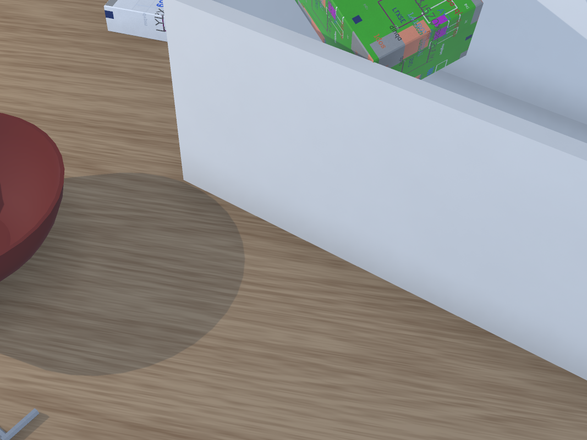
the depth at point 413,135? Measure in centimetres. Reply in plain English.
Relative to the camera, point 413,135 sits at a depth of 53.5 centimetres.
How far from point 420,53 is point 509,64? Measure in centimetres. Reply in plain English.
The direct distance between point 509,64 and point 420,53 works out to 23 centimetres.
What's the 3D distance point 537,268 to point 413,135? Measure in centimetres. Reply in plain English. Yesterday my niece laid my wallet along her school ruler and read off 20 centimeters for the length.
The direct distance between point 537,268 and point 413,135 works out to 11.2 centimetres.
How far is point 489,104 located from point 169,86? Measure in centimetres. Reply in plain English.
From point 489,104 to point 169,86 it is 28.7 centimetres.
